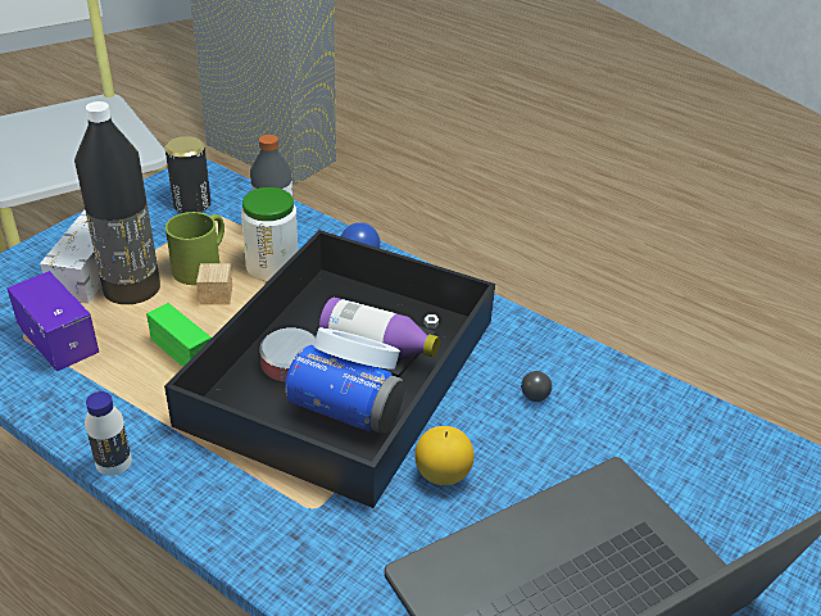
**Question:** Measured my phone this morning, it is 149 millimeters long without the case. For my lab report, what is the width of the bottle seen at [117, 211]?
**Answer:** 85 millimeters.

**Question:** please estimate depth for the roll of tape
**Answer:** 1187 millimeters.

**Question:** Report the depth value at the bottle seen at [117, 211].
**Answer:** 1309 millimeters.

